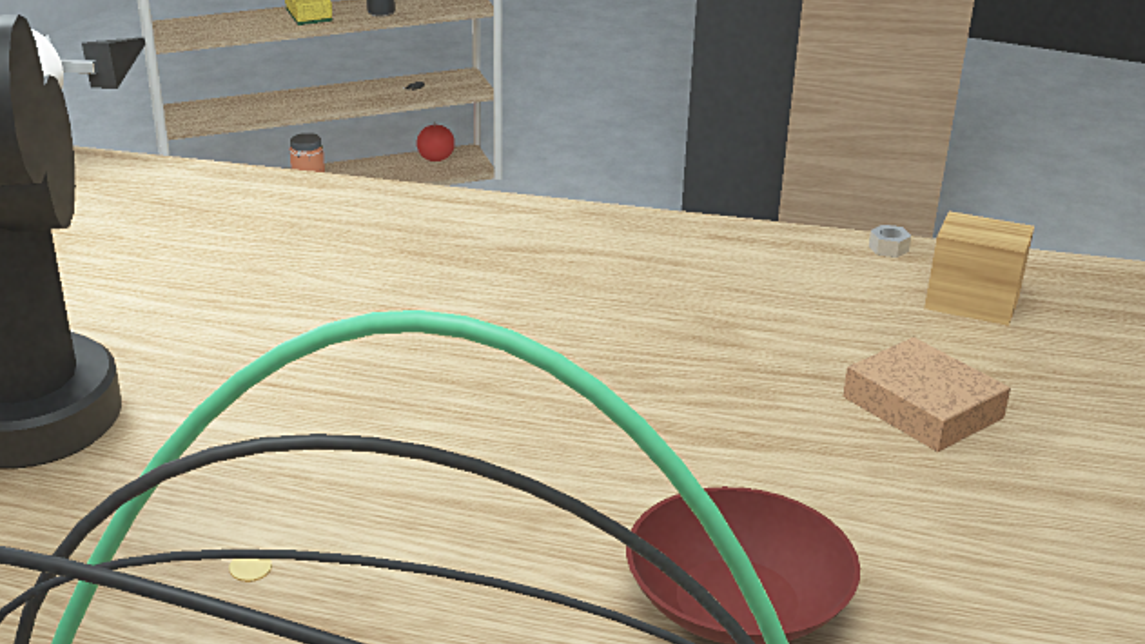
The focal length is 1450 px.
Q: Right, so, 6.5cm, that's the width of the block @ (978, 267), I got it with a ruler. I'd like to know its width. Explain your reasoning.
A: True span ~ 6.5 cm (as stated)
Answer: 6.5 cm
